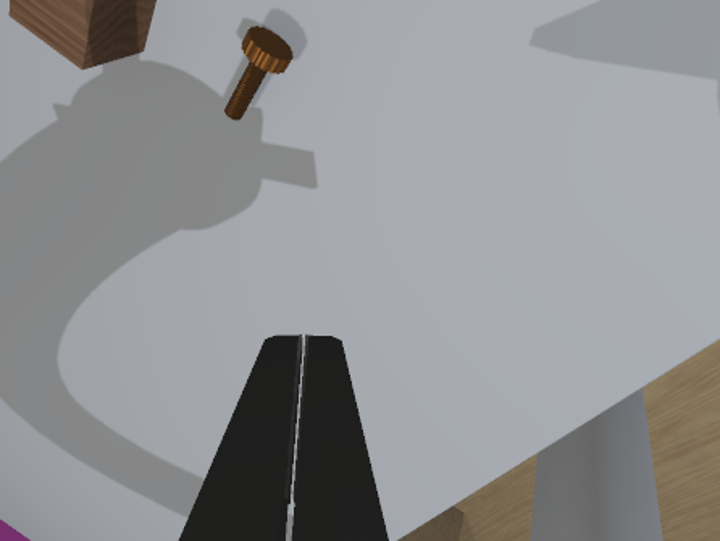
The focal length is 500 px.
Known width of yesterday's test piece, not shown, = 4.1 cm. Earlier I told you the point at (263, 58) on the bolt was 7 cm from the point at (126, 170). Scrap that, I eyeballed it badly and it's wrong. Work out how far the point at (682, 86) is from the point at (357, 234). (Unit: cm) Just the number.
13.4
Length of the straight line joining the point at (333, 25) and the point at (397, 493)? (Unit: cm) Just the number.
28.6
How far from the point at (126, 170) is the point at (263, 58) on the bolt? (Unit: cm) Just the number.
12.4
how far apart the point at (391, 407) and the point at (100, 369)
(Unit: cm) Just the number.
24.2
